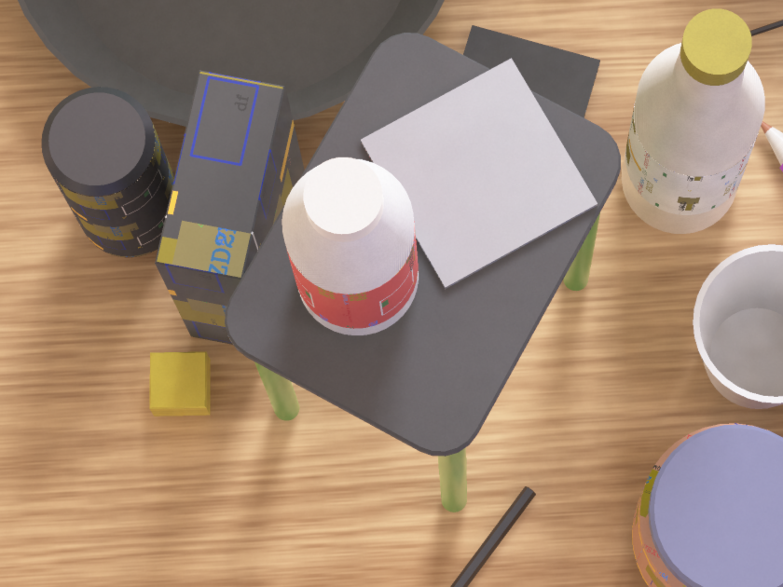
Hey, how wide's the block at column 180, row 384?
0.03 metres
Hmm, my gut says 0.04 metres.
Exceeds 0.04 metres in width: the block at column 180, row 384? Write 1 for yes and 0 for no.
0
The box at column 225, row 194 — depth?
1.26 metres
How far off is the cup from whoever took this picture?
1.41 metres
